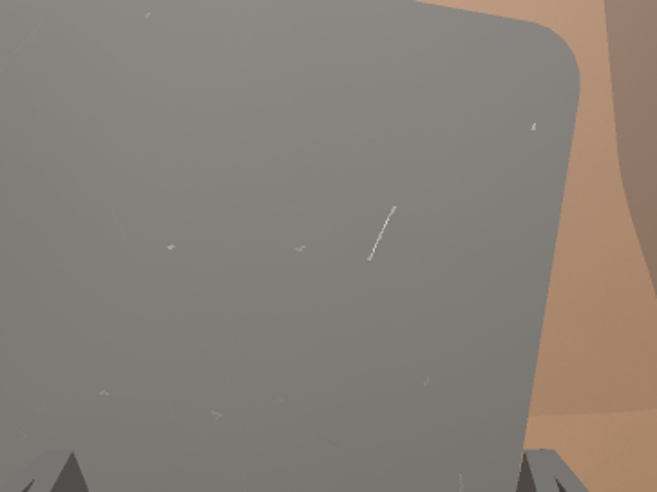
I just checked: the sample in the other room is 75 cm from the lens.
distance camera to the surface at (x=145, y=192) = 13.5 cm
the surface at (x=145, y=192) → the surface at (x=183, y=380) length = 3.8 cm
